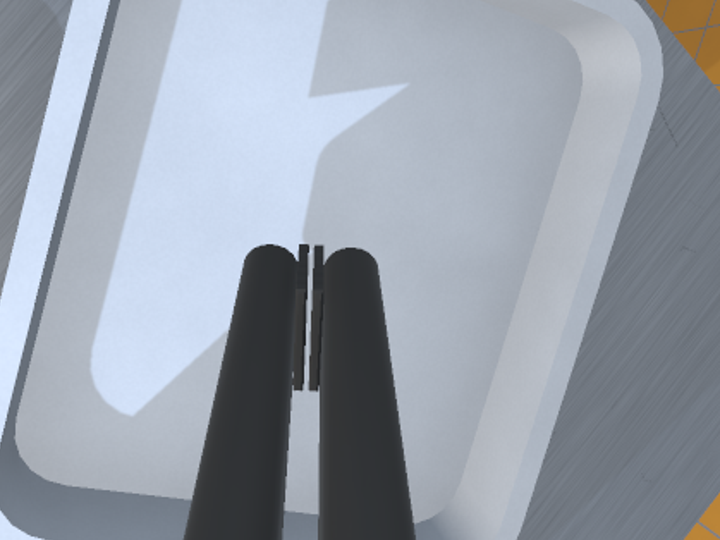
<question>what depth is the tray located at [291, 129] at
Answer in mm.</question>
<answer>The tray located at [291, 129] sits about 135 mm away.</answer>
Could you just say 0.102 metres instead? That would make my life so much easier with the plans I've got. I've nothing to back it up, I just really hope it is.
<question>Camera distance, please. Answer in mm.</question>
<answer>Somewhere near 135 mm.</answer>
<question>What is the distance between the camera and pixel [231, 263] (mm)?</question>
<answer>I'd estimate 137 mm.</answer>
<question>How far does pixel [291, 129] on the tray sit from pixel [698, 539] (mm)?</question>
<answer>Looks like 419 mm.</answer>
